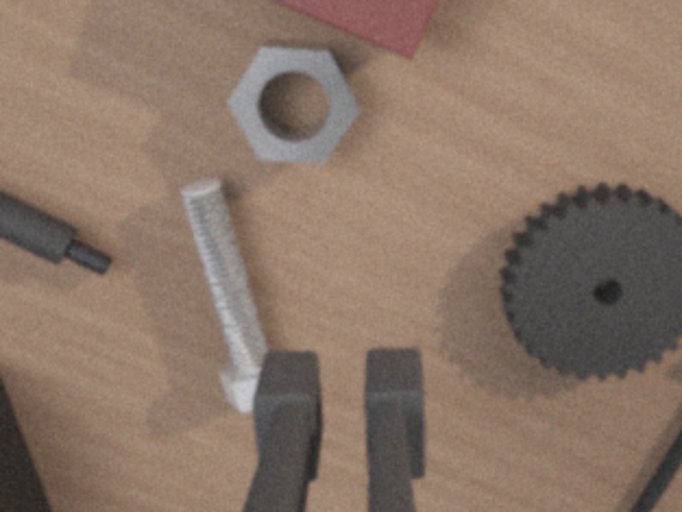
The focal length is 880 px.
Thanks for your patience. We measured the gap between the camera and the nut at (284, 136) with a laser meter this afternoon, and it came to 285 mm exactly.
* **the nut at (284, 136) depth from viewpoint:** 285 mm
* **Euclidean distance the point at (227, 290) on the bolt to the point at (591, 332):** 129 mm
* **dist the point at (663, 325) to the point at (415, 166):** 105 mm
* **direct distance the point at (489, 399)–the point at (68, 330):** 159 mm
